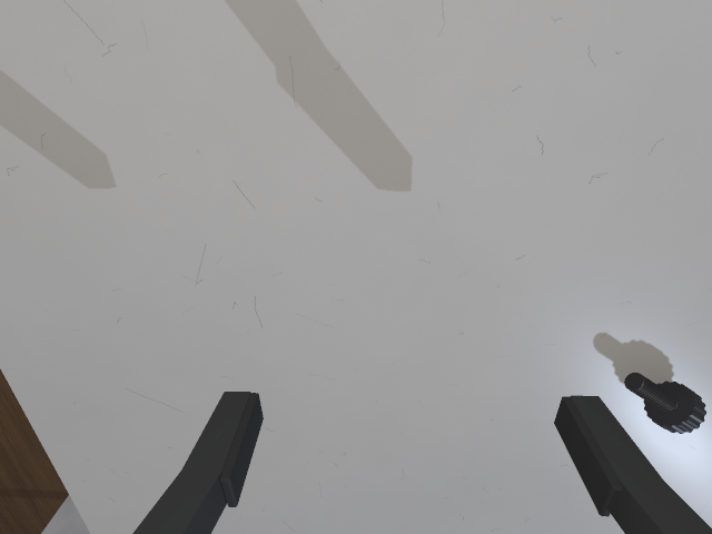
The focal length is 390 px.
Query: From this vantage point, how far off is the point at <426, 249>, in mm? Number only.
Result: 143
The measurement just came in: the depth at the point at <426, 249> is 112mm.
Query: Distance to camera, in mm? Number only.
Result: 112
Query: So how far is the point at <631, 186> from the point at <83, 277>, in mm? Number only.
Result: 159
